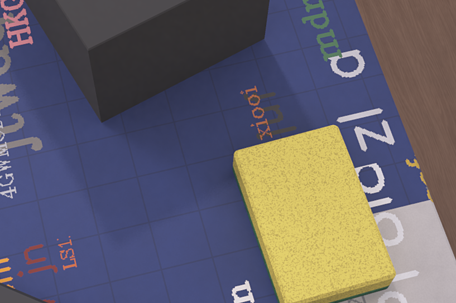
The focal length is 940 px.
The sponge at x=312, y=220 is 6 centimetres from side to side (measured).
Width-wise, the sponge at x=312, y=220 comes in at 6 centimetres.
